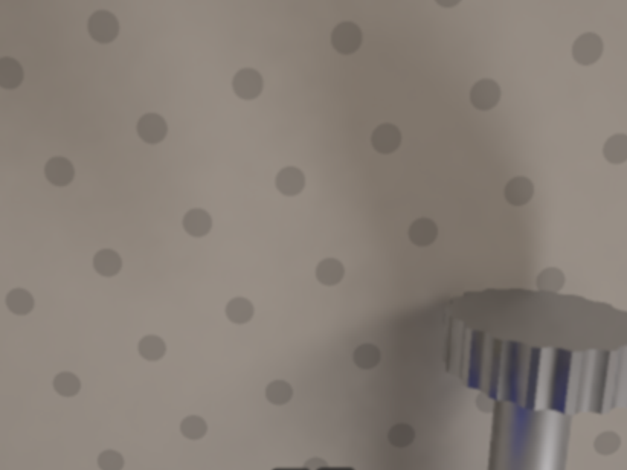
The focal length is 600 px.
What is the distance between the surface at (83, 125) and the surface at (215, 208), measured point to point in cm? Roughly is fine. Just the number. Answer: 3
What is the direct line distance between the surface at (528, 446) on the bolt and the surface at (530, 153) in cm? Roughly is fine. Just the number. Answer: 6
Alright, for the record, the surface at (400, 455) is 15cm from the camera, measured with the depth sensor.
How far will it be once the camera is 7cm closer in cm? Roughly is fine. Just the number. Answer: 8
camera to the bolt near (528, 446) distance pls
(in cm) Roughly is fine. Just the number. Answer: 12
